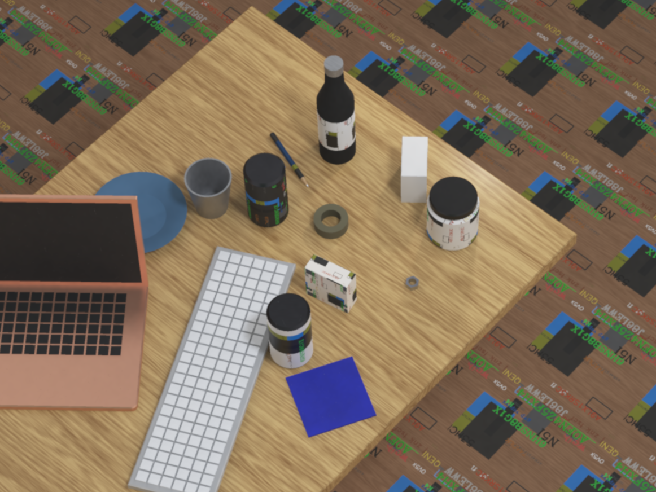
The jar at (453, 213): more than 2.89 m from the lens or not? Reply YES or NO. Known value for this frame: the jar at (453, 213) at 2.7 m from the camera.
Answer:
NO.
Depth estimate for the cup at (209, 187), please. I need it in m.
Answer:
2.82 m.
